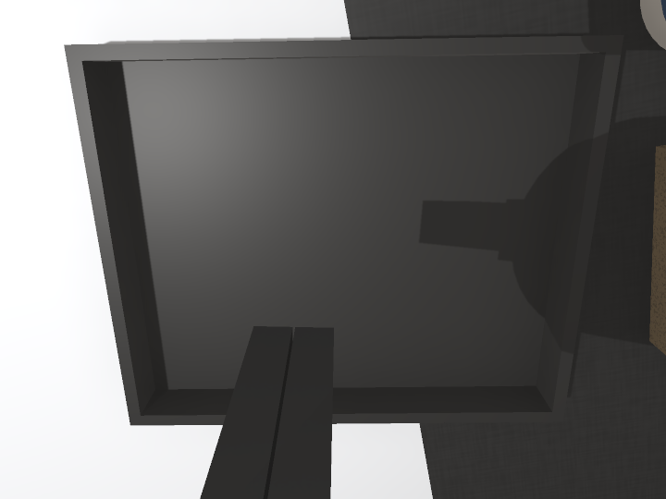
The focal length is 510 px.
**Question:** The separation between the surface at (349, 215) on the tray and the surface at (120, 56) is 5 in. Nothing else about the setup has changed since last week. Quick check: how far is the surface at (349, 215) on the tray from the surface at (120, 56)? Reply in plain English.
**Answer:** In the real scene, the surface at (349, 215) on the tray and the surface at (120, 56) are separated by 5 in, point to point.

